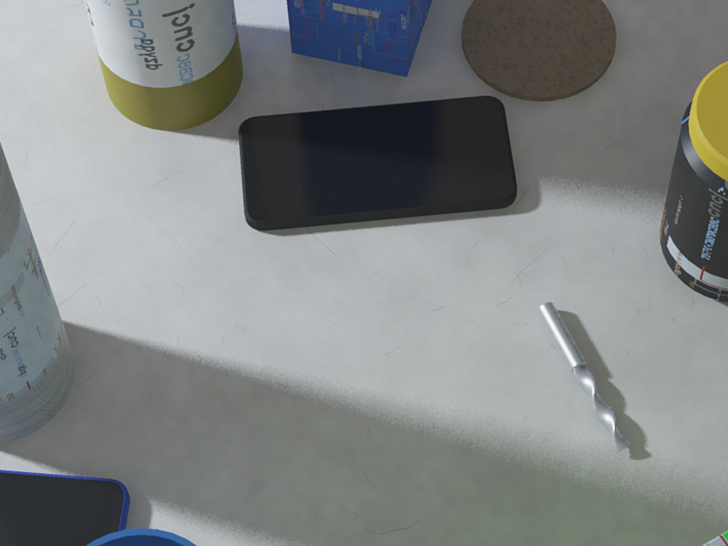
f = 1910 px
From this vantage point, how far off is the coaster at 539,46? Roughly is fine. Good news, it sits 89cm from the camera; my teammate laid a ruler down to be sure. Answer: In camera coordinates, the coaster at 539,46 has a depth of 89cm.
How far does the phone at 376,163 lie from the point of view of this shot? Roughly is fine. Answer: In camera coordinates, the phone at 376,163 has a depth of 86cm.
